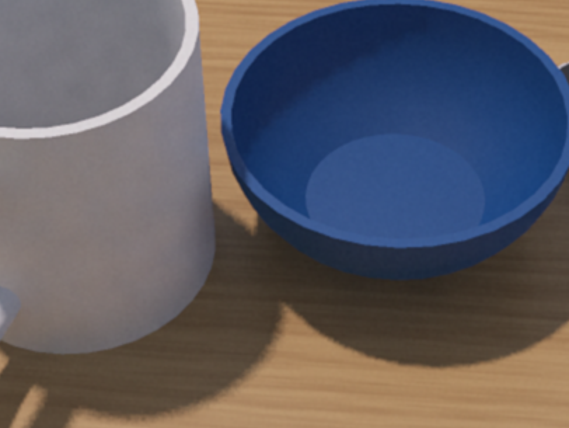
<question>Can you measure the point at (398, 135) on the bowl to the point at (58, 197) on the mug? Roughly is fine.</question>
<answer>Roughly 13 cm.</answer>
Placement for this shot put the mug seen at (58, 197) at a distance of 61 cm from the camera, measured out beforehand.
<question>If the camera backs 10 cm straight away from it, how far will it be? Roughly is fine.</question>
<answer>71 cm.</answer>
